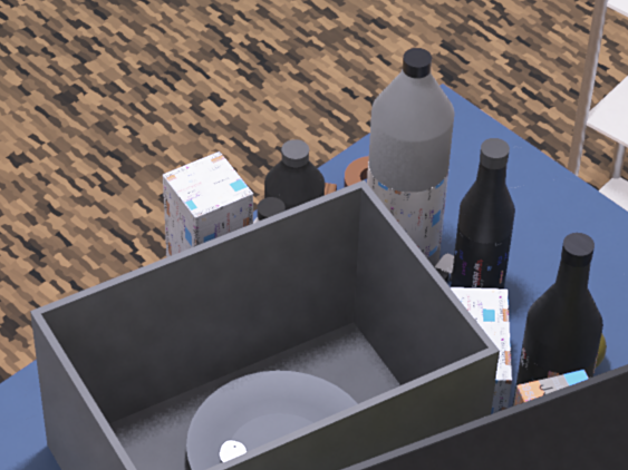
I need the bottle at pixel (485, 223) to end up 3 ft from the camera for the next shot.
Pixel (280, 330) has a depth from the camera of 7 ft.
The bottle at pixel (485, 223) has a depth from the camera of 7 ft.
